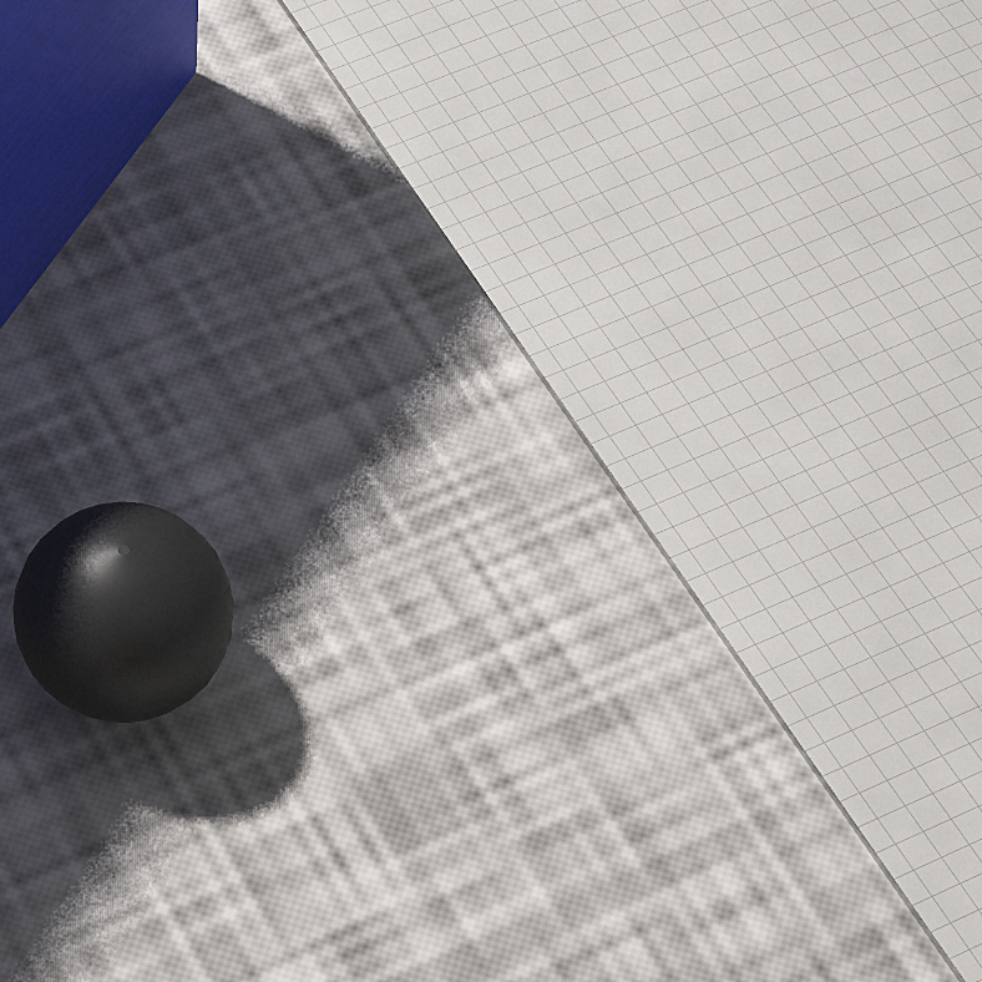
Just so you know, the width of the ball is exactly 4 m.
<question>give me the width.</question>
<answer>It looks closer to 4 cm, so I'd double-check that 4 m.</answer>
